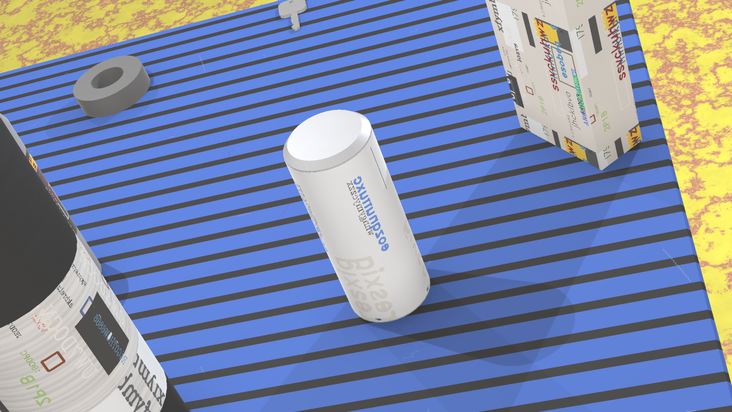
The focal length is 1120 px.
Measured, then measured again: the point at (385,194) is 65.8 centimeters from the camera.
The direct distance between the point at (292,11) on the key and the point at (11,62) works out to 206.6 centimeters.
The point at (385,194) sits 65.8 centimeters from the camera.
